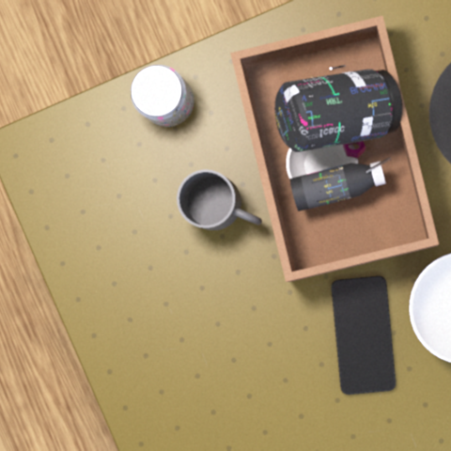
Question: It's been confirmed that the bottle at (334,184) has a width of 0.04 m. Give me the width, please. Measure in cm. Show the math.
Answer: Actual size = 4.0 cm, as given
So the width is 4.0 cm.
